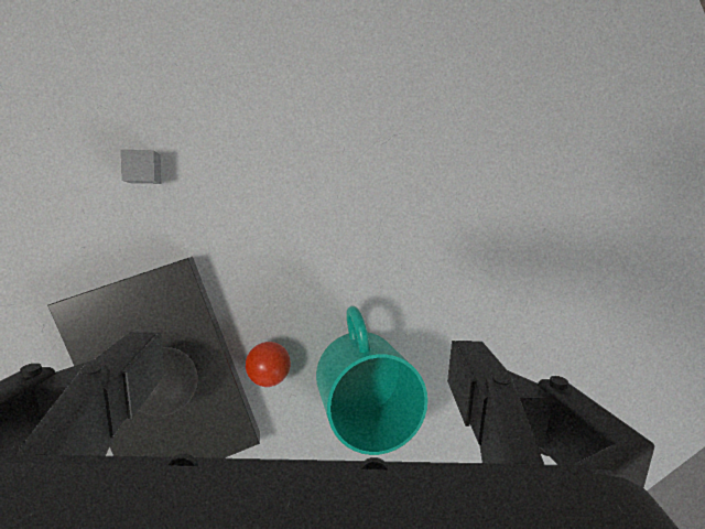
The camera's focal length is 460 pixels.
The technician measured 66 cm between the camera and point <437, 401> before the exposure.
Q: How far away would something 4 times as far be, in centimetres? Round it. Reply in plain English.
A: That would be 264 cm.
